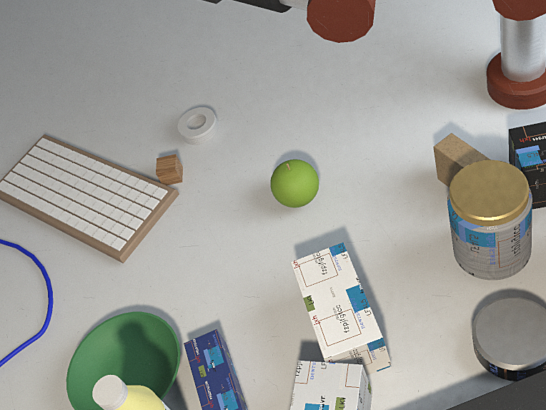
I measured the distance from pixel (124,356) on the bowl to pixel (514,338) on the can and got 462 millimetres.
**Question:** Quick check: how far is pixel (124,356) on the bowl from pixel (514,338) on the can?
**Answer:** 462 millimetres.

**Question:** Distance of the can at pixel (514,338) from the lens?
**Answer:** 766 millimetres.

